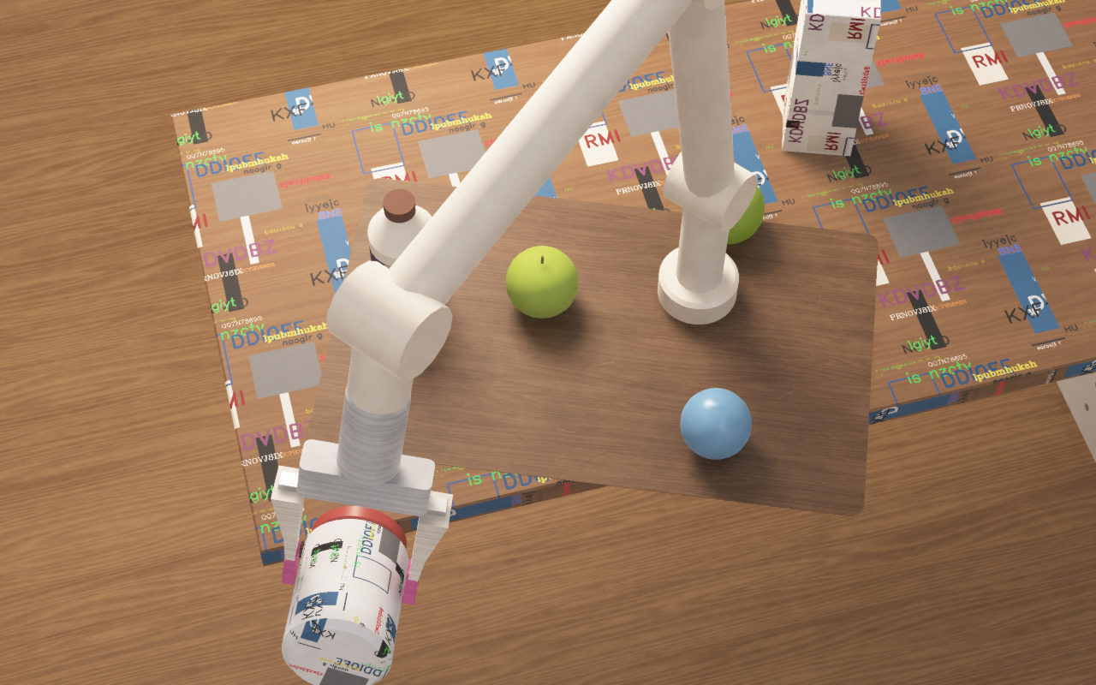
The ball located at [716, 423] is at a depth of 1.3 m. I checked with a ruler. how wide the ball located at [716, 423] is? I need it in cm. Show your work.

Depth ≈ 130.0 cm (as stated)
Edges: (684, 439), (747, 407)
Size in the image = √((747 − 684)² + (439 − 407)²) = 71 px
Focal length ≈ 1890 px
Actual size = depth × size in the image ÷ focal length = 130.0 × 71 ÷ 1890 = 4.9 cm
